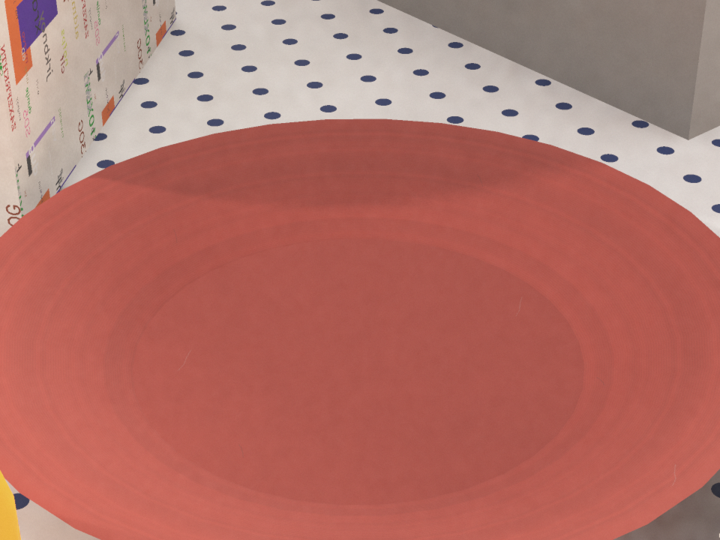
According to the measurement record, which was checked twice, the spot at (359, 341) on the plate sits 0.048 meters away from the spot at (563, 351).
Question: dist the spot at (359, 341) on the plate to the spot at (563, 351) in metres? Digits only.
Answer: 0.048

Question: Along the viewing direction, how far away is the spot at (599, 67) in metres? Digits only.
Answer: 0.463

